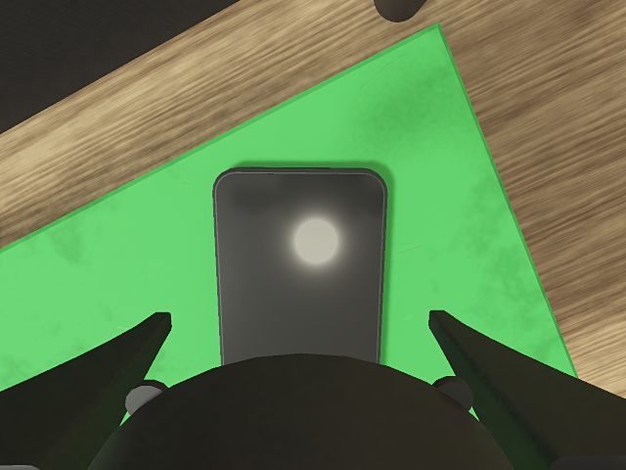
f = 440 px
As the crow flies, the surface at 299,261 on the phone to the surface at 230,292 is 3.4 centimetres.
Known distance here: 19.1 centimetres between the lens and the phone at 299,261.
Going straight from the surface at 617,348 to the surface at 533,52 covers 64.2 centimetres.
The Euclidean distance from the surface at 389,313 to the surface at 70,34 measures 63.4 centimetres.
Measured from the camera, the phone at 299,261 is 19.1 centimetres away.
